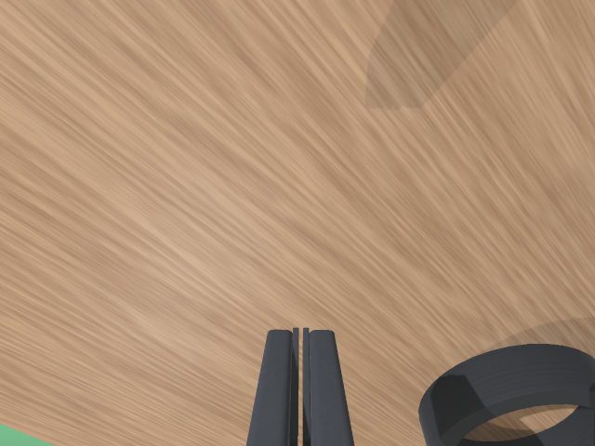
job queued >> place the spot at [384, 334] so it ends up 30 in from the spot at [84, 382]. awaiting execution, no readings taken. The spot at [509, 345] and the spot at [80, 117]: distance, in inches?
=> 7.9
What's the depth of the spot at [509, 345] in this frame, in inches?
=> 7
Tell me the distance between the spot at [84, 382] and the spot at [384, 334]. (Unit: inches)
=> 6
